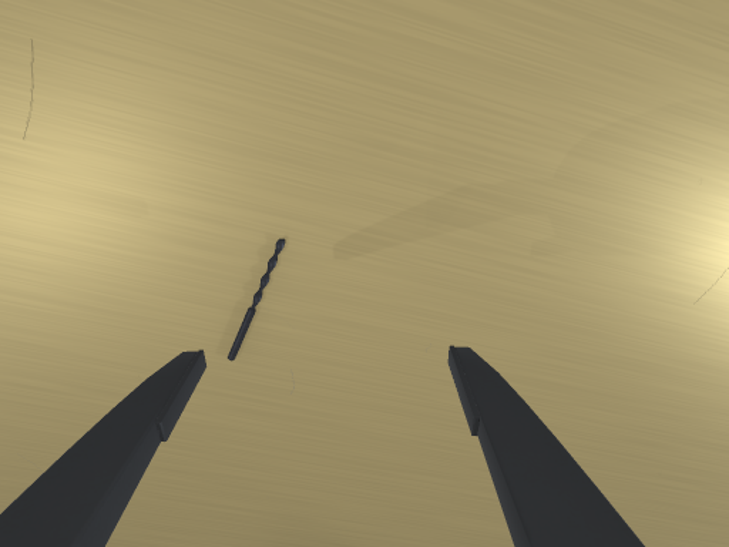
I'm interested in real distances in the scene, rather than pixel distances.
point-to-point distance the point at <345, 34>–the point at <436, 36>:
3 cm
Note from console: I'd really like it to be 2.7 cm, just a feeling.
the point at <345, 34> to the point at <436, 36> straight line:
3 cm
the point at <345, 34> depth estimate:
13.4 cm
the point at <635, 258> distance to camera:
17 cm
